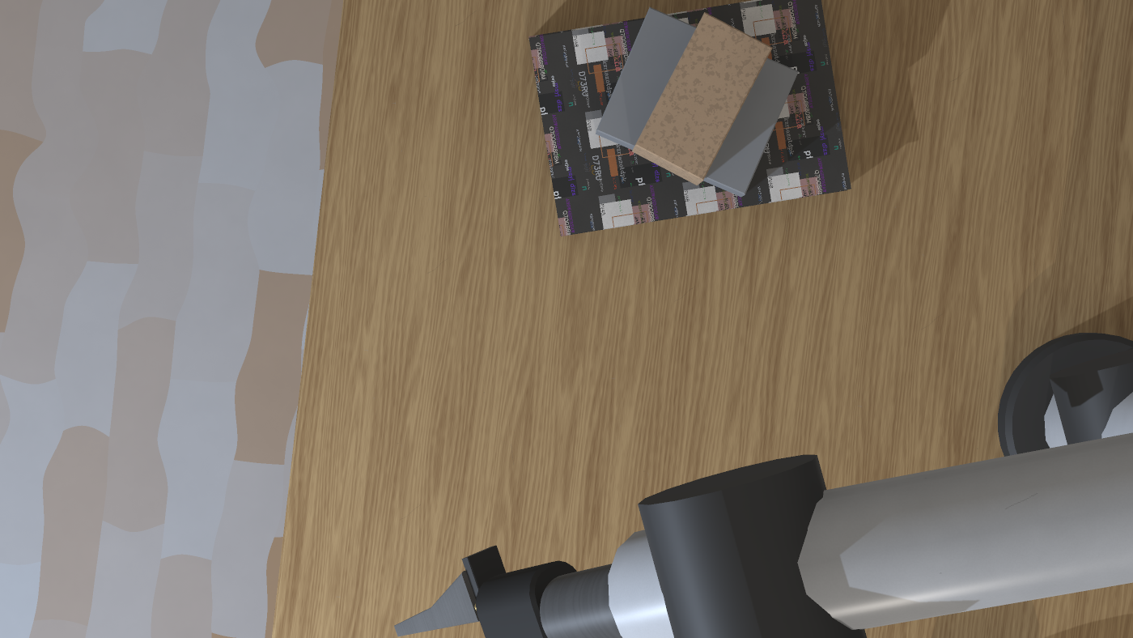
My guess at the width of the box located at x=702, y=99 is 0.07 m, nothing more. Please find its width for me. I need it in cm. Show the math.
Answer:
Distance ≈ 149.5 cm
Edge pixels: (668, 82), (736, 117)
Apparent size = √((736 − 668)² + (117 − 82)²) = 76 px
Focal length ≈ 2450 px
Actual size = distance × apparent size ÷ focal length = 149.5 × 76 ÷ 2450 = 4.6 cm
